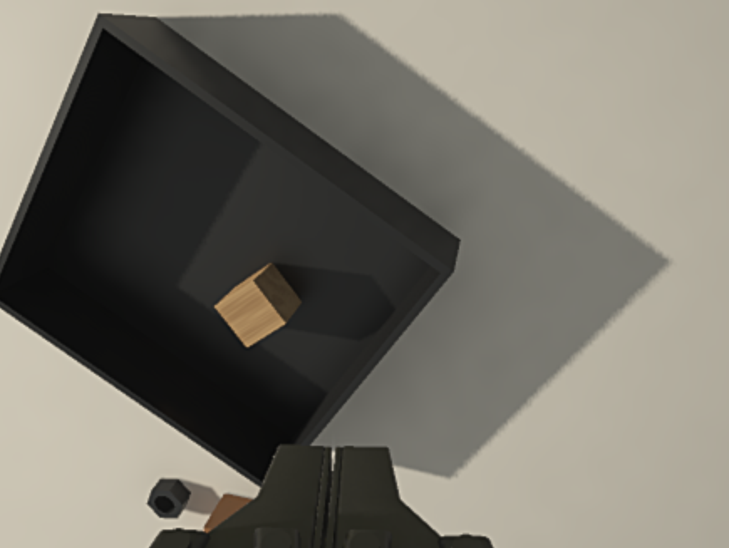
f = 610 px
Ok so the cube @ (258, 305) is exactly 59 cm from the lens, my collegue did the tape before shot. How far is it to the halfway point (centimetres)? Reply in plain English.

Going by the figure you gave, it's 29.5 centimetres.

